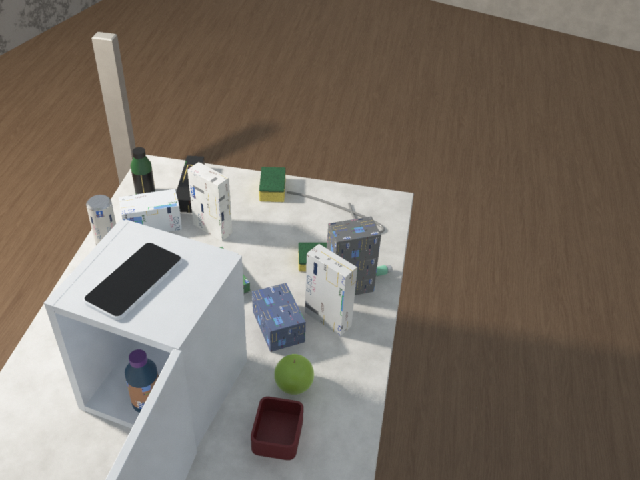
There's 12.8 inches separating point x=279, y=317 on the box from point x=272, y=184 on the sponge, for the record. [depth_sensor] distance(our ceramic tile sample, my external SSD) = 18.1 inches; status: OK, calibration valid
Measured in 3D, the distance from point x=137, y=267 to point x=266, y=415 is 10.4 inches.
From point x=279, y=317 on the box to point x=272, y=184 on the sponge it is 12.8 inches.
